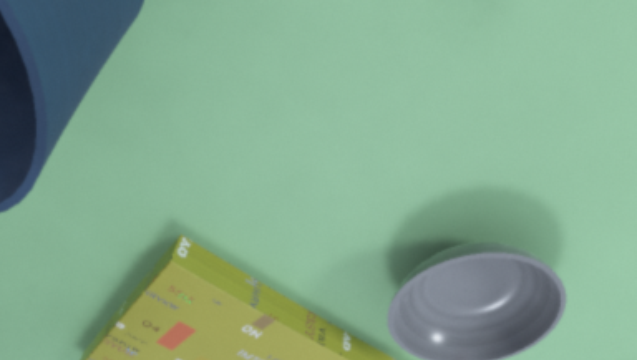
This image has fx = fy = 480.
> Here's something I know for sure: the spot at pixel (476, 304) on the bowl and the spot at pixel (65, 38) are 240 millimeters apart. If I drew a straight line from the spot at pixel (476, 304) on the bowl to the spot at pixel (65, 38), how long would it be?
Straight line: 240 millimeters.
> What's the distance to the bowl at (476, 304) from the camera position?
That's 258 millimeters.
